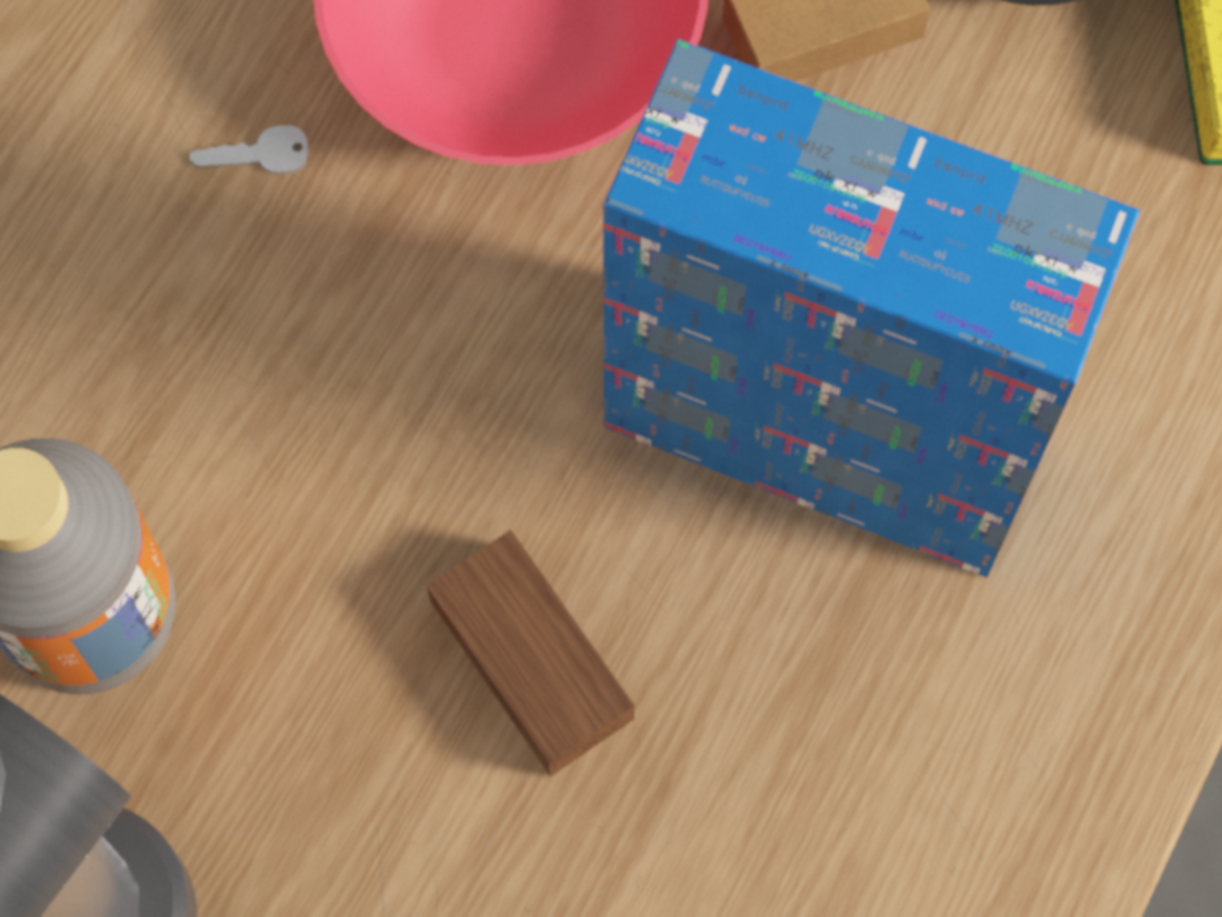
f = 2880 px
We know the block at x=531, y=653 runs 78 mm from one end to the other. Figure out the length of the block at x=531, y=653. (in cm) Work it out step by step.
True size = 7.8 cm (from the question)
Answer: 7.8 cm
